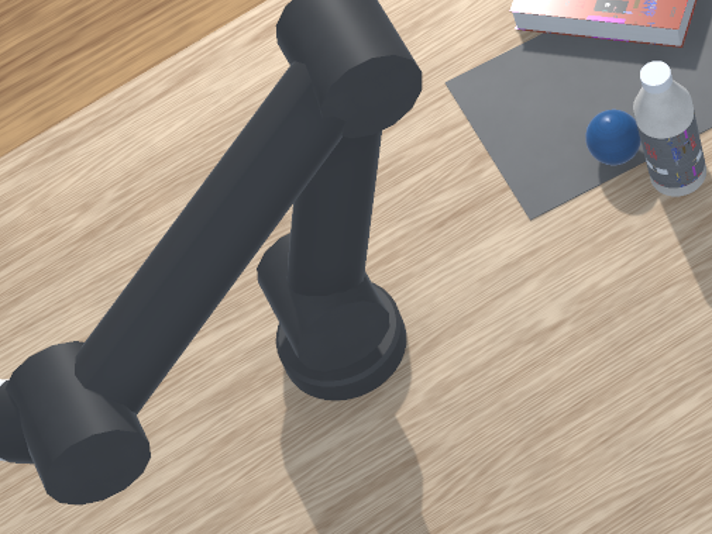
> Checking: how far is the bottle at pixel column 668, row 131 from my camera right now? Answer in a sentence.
The camera is 2.6 metres from the bottle at pixel column 668, row 131.
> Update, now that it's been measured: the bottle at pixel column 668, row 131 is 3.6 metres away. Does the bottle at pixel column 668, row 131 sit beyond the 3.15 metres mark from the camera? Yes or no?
Yes
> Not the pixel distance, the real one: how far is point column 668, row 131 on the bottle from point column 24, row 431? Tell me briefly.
Straight line: 0.98 metres.
